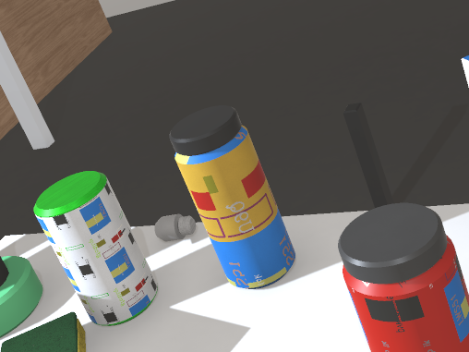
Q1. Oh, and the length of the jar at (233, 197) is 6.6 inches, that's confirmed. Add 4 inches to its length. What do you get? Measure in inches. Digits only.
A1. 10.6

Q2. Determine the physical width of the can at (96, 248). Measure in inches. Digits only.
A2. 2.8

